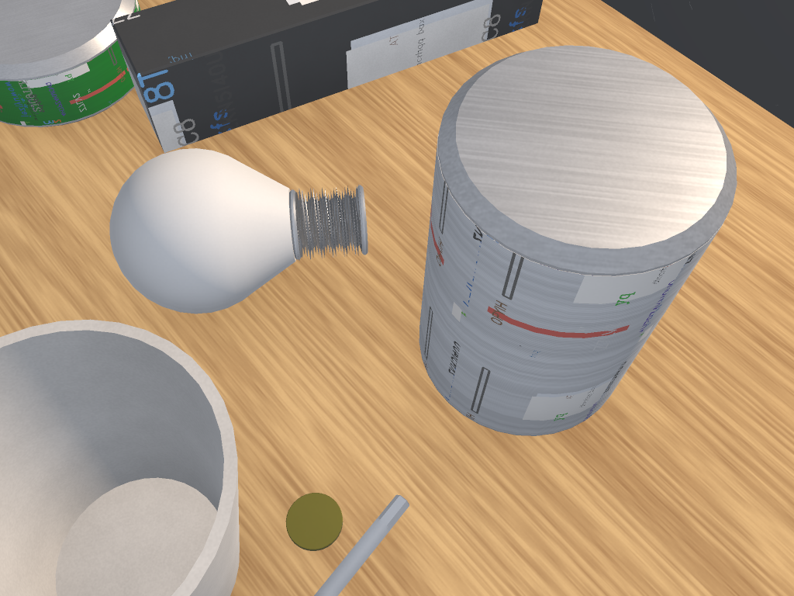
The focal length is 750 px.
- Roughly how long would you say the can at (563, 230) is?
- 0.123 m.
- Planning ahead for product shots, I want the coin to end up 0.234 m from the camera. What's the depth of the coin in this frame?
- 0.242 m.
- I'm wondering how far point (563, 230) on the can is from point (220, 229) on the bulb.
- 0.118 m.
